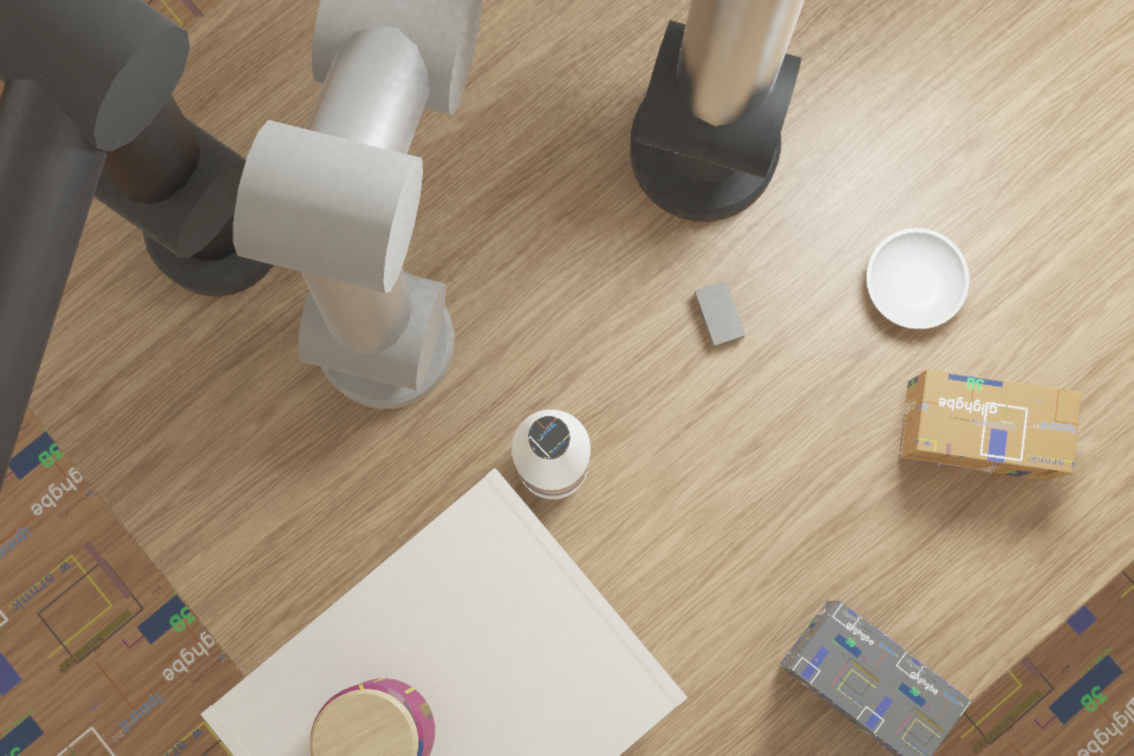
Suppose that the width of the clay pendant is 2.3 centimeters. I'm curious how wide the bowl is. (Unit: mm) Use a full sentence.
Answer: For the bowl, the width is 84 mm.
